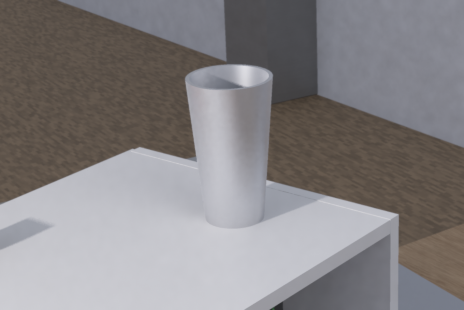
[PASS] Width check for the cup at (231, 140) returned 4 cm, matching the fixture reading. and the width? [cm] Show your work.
True size: about 4.0 cm (from the question)
So the width is 4.0 cm.
